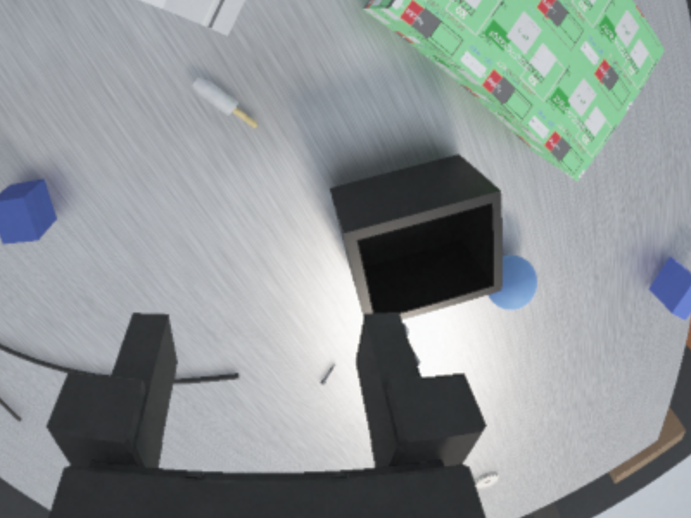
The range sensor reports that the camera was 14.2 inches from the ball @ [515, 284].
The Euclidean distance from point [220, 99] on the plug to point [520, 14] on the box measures 8.1 inches.
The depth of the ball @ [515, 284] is 14.2 inches.
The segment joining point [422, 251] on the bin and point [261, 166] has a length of 6.2 inches.
